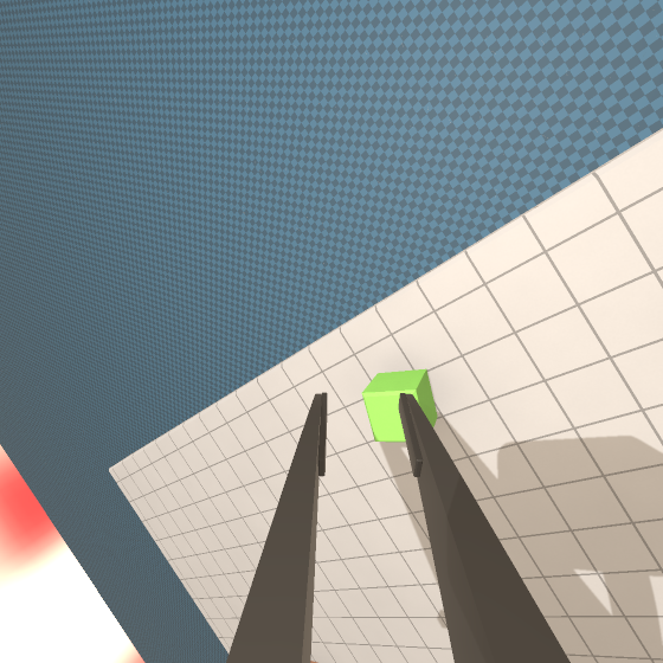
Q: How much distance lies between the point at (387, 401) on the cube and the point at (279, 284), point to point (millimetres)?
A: 1185
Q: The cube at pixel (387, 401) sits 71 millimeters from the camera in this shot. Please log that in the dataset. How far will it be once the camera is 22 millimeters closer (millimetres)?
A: 49
